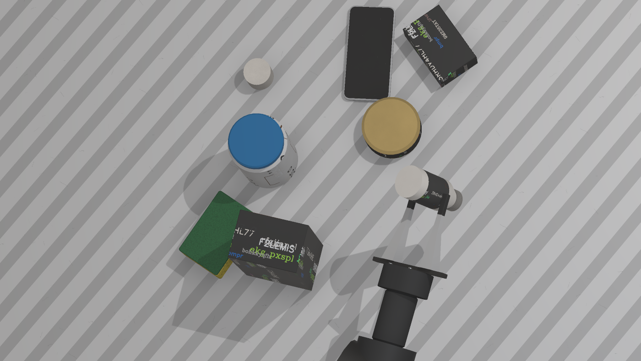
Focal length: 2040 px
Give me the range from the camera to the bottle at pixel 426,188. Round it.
Around 2.7 m.
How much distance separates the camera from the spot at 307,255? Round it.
It's roughly 2.8 m from the lens.
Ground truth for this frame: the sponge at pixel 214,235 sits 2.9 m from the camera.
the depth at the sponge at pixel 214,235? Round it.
The stated value is 2.9 m.
